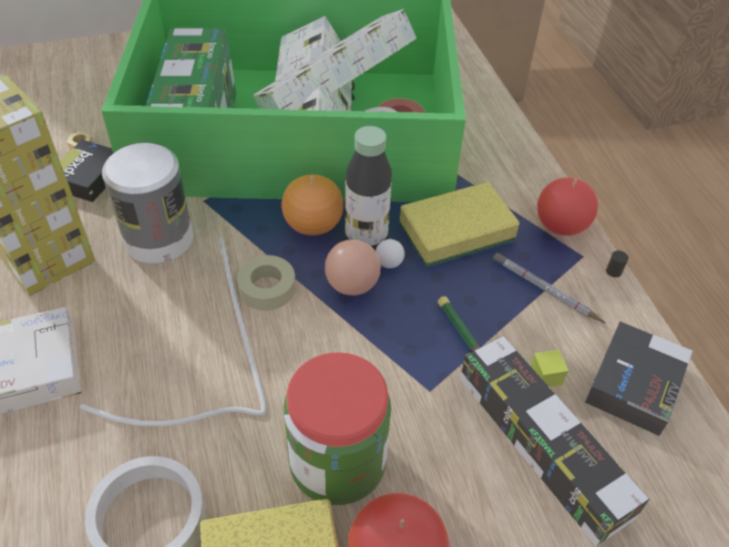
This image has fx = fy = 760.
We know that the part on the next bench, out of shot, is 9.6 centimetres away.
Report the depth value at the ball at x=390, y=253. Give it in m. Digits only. 0.8
